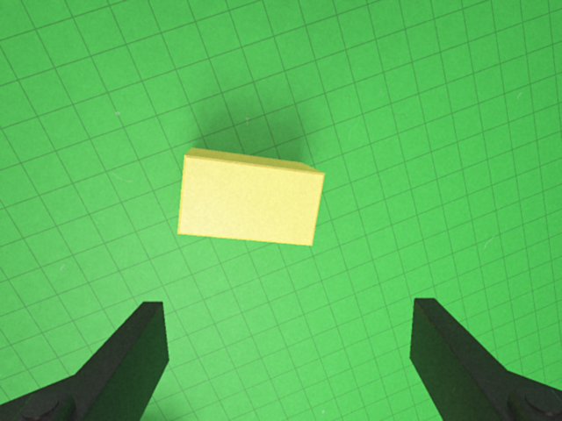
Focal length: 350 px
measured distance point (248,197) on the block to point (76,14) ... 0.152 meters
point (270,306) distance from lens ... 0.279 meters
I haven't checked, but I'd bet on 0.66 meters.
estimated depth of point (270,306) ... 0.279 meters
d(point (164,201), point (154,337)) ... 0.174 meters
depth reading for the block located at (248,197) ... 0.195 meters
